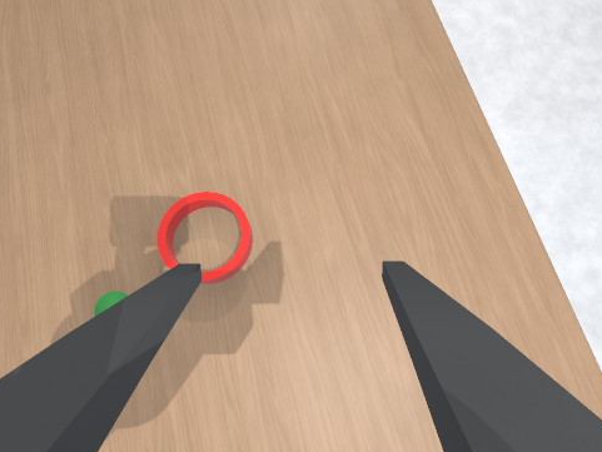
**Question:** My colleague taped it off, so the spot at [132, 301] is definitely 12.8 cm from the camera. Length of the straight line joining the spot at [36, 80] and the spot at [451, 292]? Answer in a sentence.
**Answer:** It comes to 57.3 cm.

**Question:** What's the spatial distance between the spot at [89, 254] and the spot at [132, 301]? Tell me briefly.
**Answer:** Straight line: 38 cm.

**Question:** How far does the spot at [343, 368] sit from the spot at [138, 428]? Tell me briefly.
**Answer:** 21.4 cm

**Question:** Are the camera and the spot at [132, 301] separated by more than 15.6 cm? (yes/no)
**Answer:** No.

